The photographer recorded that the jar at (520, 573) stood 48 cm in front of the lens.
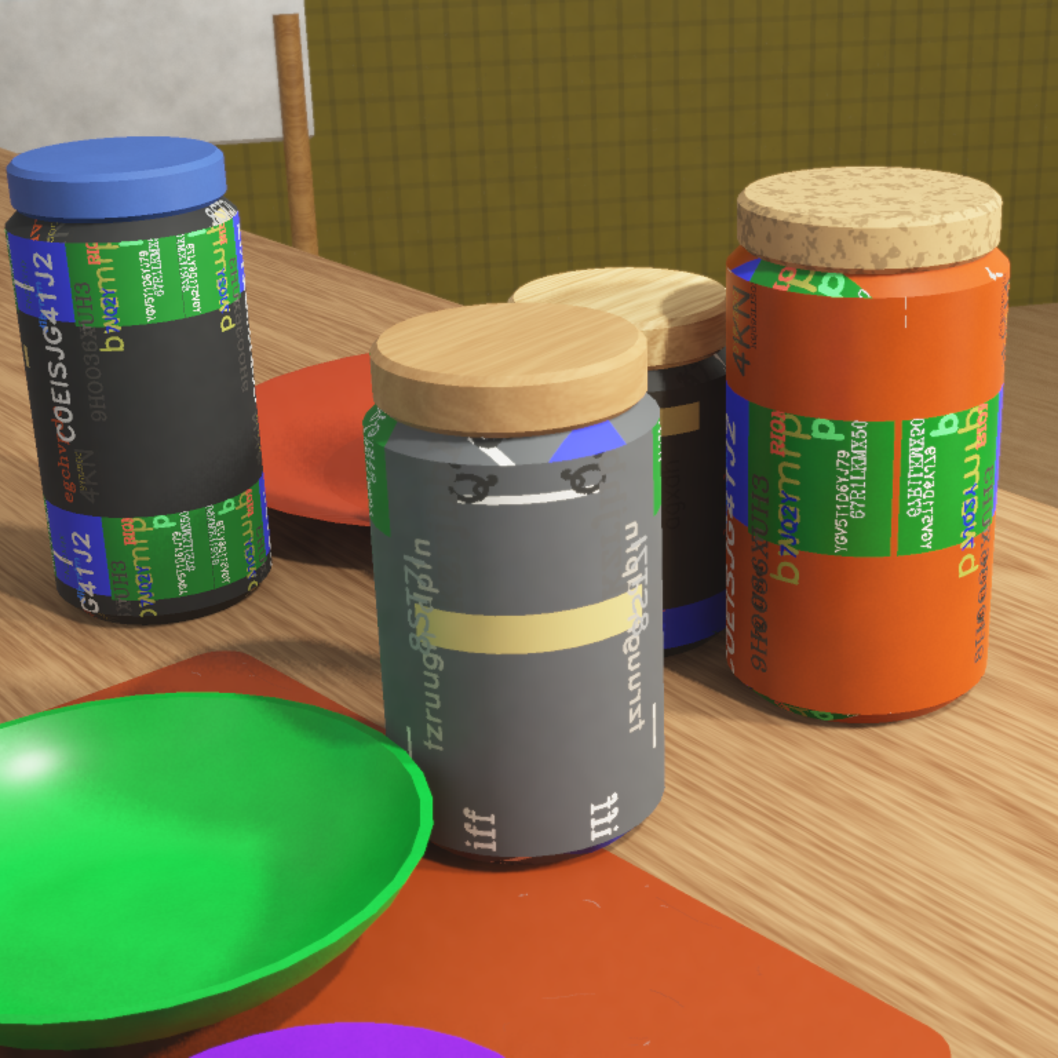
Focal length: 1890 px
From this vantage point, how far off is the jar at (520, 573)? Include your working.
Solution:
Depth = 48.0 cm (as stated)
So the depth is 48.0 cm.
